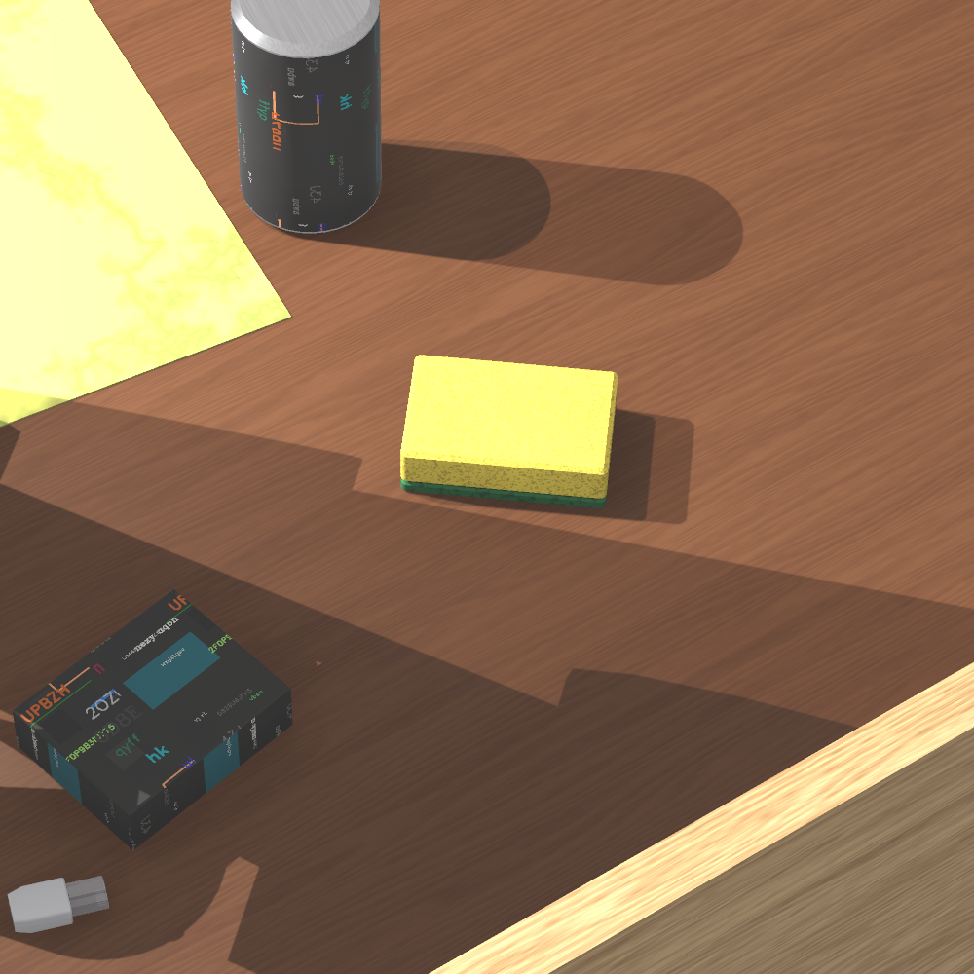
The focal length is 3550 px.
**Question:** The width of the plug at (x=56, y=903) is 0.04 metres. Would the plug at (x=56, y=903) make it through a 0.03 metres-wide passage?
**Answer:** No

